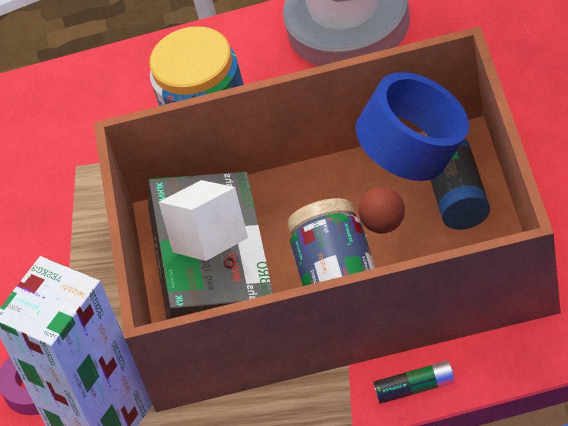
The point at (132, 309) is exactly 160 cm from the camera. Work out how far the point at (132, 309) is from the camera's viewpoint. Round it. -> 160 cm
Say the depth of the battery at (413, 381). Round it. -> 161 cm
